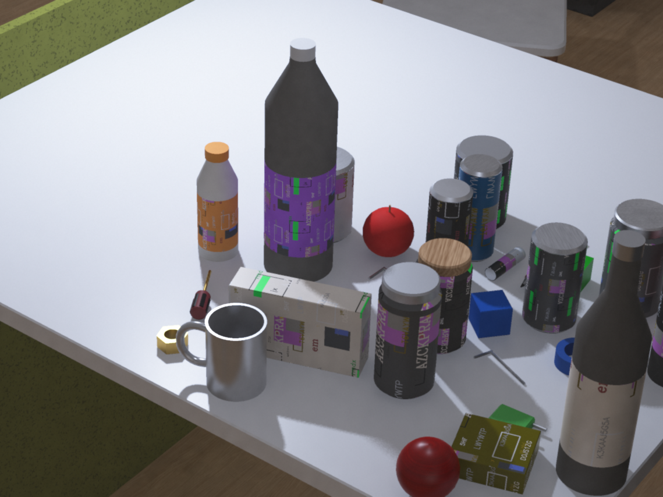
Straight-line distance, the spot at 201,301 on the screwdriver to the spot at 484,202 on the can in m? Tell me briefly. approx 0.37 m
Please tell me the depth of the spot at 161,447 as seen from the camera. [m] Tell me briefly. Somewhere near 3.03 m.
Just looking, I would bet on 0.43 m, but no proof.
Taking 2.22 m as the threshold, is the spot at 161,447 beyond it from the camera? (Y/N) Y
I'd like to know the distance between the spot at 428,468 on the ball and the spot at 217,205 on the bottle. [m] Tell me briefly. 0.5 m or so.
